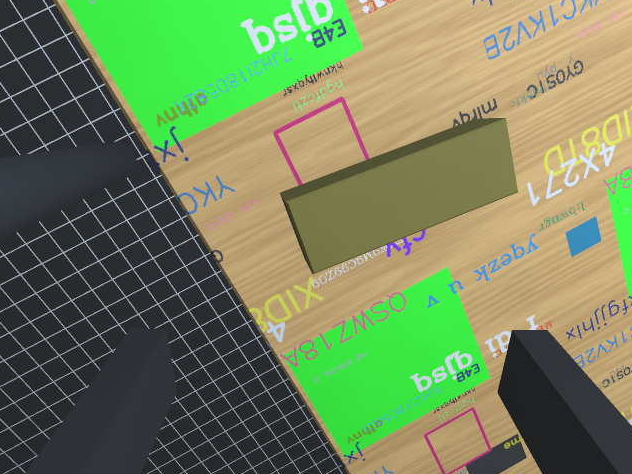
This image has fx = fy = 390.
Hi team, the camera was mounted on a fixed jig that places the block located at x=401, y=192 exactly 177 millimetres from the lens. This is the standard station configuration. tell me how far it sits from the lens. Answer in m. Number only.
0.177

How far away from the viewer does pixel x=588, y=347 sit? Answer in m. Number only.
0.26

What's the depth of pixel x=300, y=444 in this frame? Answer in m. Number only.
1.185

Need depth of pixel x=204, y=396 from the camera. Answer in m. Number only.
1.077

